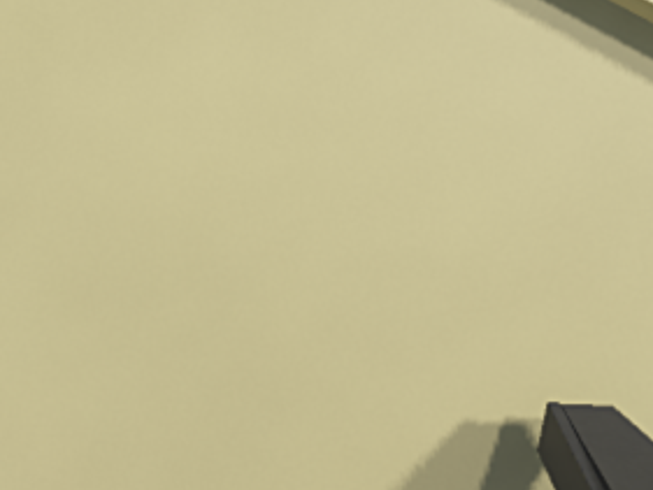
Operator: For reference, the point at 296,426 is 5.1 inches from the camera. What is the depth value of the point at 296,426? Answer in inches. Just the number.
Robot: 5.1
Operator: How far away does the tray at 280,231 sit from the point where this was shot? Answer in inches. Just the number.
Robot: 5
